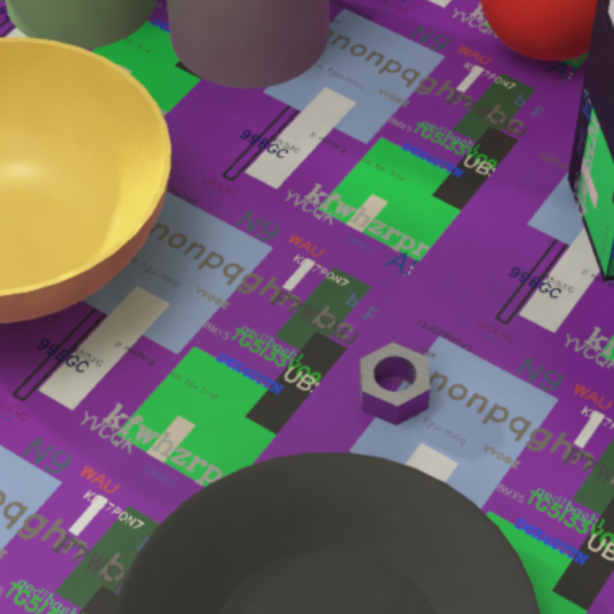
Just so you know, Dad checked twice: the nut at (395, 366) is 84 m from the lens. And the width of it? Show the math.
84 m can't be right, so I'll go by the picture.
Depth ≈ 84.2 cm
Edge pixels: (360, 385), (428, 381)
Size in the image = √((428 - 360)² + (385 - 381)²) = 68 px
Focal length ≈ 1790 px
True size = depth · size in the image / focal length = 84.2 · 68 / 1790 = 3.2 cm
